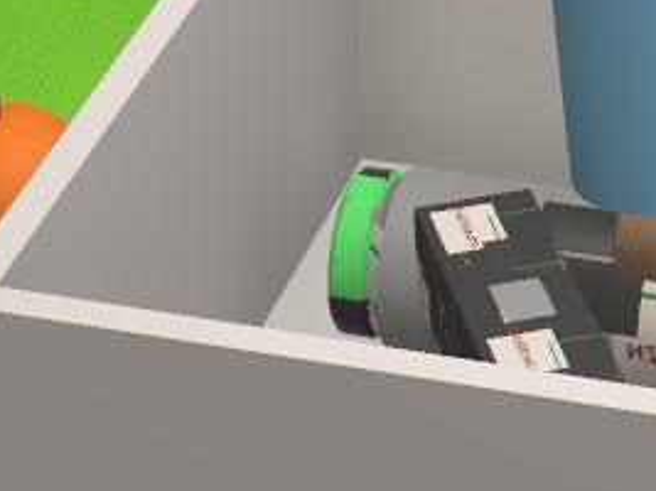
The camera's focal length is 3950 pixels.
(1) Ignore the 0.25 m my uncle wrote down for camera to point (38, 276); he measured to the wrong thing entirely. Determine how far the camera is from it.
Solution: 1.25 m
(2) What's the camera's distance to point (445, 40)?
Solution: 1.54 m
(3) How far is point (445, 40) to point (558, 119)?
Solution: 0.05 m
